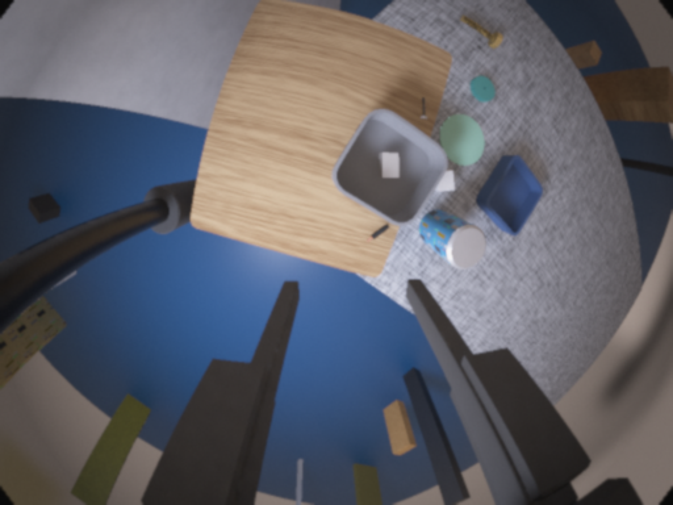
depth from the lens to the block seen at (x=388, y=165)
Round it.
About 37 centimeters from the camera.

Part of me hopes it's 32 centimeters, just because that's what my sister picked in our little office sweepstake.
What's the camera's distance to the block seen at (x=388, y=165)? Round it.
About 37 centimeters.

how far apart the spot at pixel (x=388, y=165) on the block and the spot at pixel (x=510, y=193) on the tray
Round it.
About 27 centimeters apart.

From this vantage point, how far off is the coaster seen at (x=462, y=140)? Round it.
I'd say 38 centimeters.

